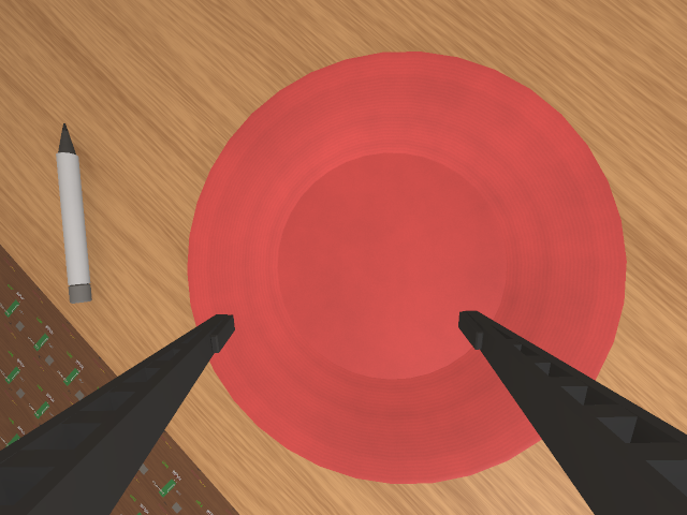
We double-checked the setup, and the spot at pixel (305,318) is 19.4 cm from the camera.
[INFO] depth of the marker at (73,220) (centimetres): 20.9
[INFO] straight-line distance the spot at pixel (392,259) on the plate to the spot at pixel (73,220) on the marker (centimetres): 21.9
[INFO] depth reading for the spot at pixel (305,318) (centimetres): 19.4
